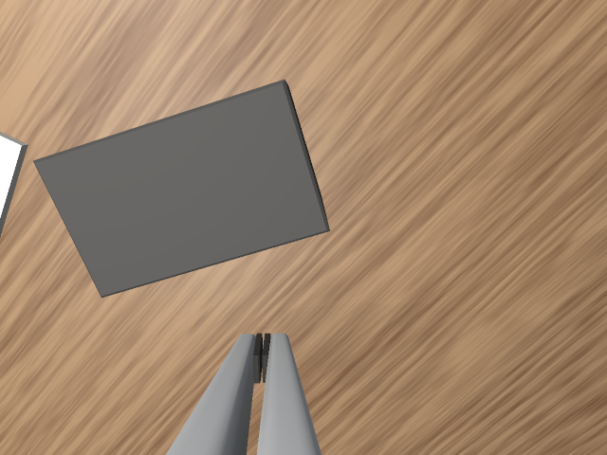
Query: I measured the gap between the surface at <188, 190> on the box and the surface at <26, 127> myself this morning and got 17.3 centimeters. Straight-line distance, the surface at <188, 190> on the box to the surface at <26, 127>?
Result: 17.3 centimeters
